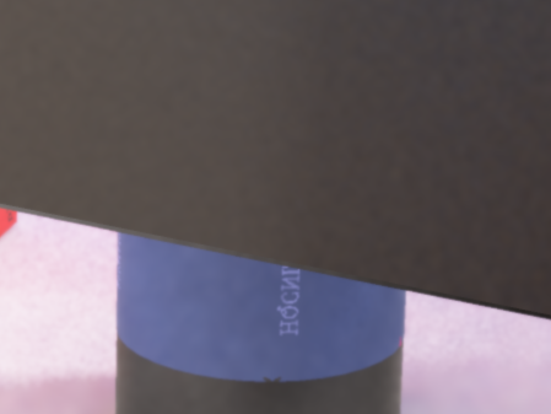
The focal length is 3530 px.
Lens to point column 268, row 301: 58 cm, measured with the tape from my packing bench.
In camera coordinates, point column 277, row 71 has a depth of 43 cm.
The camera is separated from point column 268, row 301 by 58 cm.
